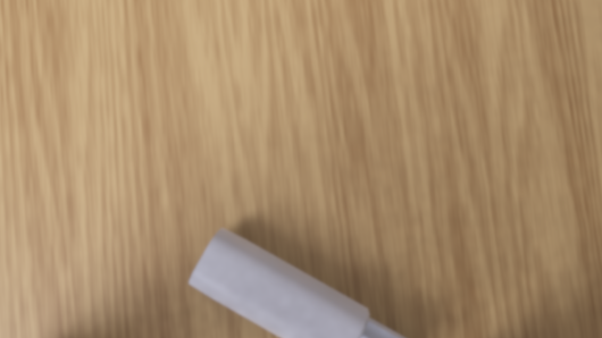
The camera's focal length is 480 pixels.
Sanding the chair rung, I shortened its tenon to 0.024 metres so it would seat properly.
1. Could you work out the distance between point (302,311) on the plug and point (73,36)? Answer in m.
0.091
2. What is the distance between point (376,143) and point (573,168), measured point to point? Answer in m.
0.049
